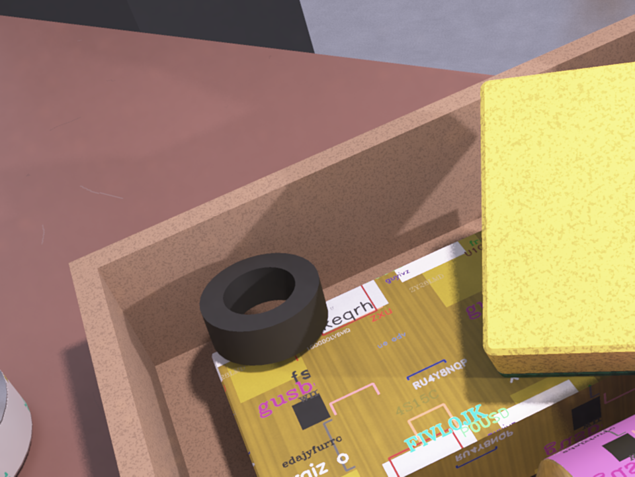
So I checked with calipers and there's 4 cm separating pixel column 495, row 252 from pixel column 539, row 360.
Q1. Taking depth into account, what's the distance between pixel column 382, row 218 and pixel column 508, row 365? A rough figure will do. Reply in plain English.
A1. Straight line: 13 cm.

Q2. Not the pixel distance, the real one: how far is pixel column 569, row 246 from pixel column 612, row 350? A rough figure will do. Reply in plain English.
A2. It comes to 4 cm.

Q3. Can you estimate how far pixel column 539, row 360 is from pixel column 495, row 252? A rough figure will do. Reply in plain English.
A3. From what you told me, 4 cm.

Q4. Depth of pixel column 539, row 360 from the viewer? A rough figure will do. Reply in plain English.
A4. 31 cm from the camera.

